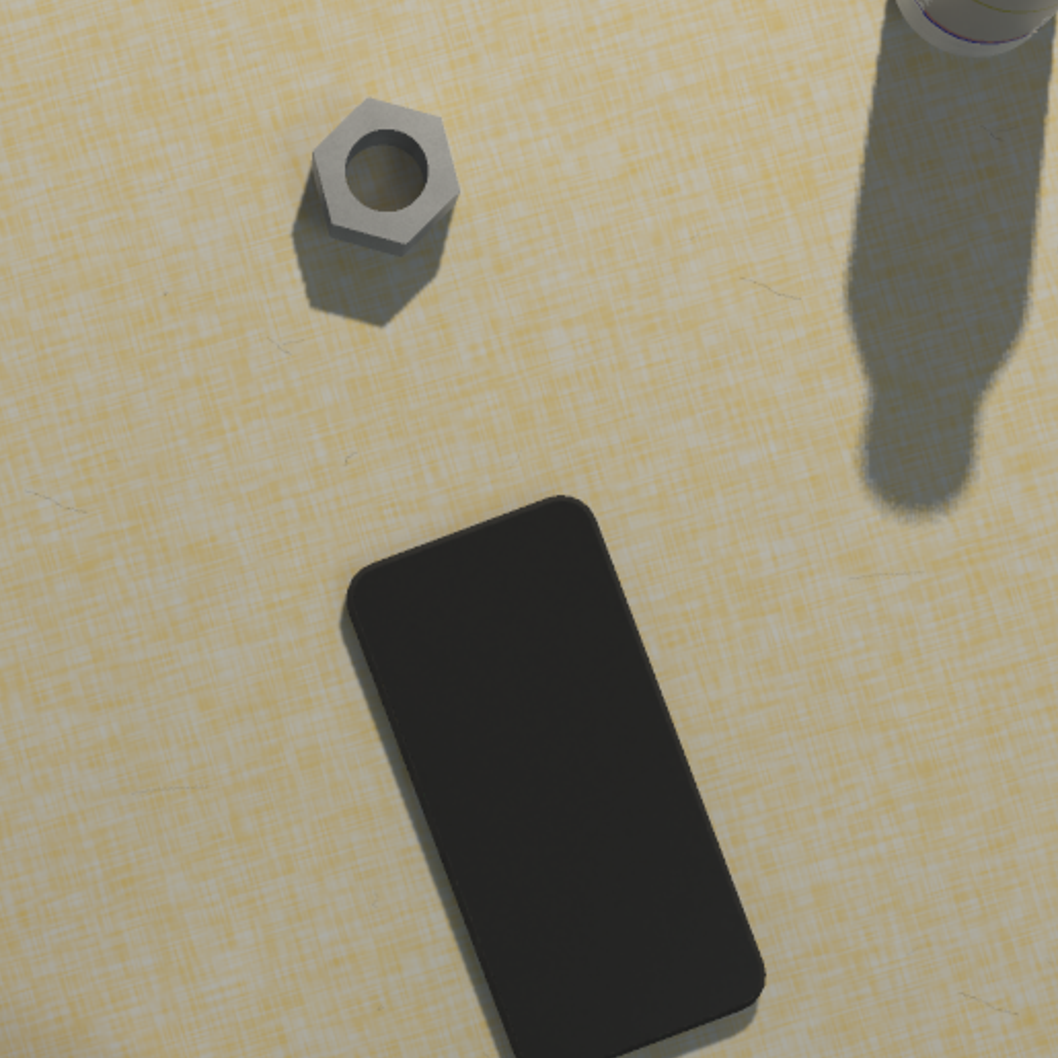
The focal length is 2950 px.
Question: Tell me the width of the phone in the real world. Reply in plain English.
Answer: About 7.8cm across.

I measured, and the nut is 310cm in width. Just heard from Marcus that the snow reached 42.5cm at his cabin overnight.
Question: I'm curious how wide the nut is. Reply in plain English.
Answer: 310cm can't be right. It looks like about 4.3cm.

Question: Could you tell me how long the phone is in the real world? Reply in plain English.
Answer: I'd say 16cm.

